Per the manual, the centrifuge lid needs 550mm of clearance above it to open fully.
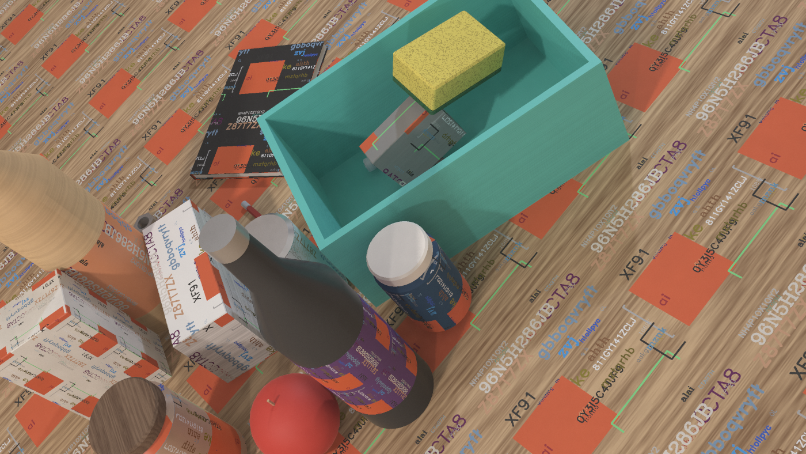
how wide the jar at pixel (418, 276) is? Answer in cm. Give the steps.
Distance from the camera ≈ 79.2 cm
Opposite edges: (393, 300), (444, 253)
Apparent size = √((444 - 393)² + (300 - 253)²) = 69 px
Focal length ≈ 890 px
Physical size = distance from the camera × apparent size / focal length = 79.2 × 69 / 890 = 6.1 cm
